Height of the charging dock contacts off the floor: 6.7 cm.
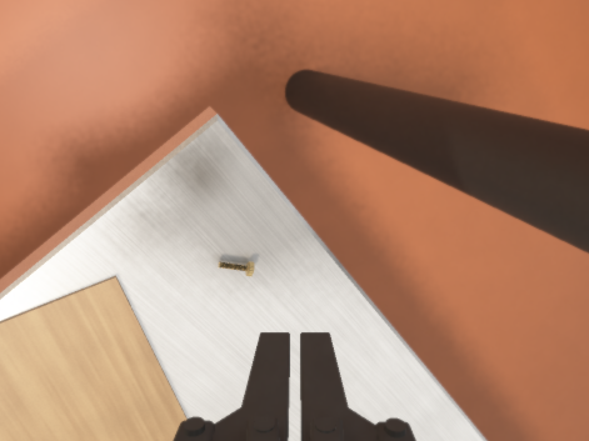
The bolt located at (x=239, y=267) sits 24.2 cm from the camera.
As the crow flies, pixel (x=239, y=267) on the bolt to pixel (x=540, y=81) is 117.9 cm.
